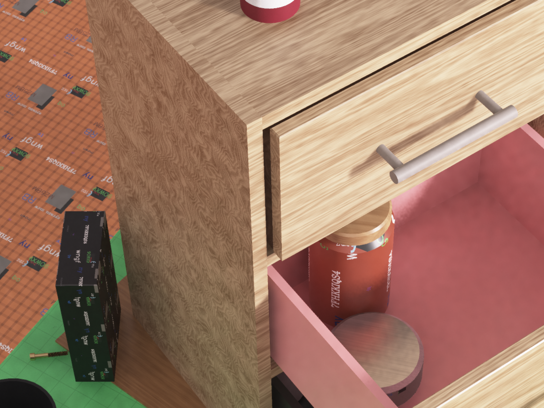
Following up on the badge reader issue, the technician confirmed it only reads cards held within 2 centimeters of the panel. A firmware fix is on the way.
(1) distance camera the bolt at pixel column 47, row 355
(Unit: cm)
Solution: I'd estimate 154 centimeters.
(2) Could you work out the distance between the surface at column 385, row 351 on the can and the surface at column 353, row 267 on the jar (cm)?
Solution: Around 8 centimeters, point to point.
